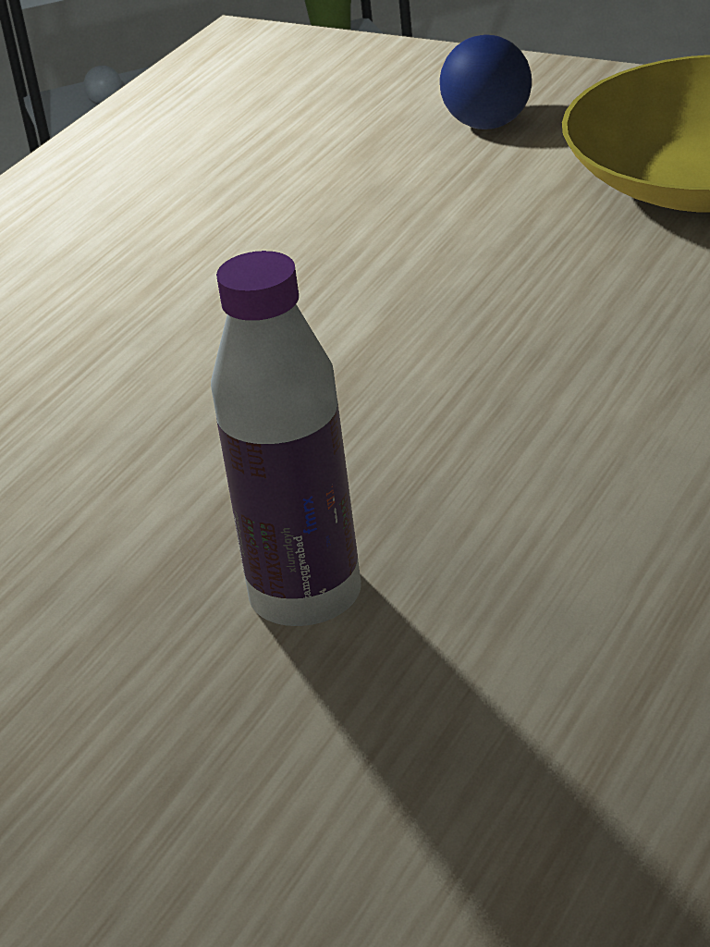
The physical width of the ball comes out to 5.5 centimetres.
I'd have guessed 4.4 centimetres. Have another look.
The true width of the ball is 5.5 centimetres.
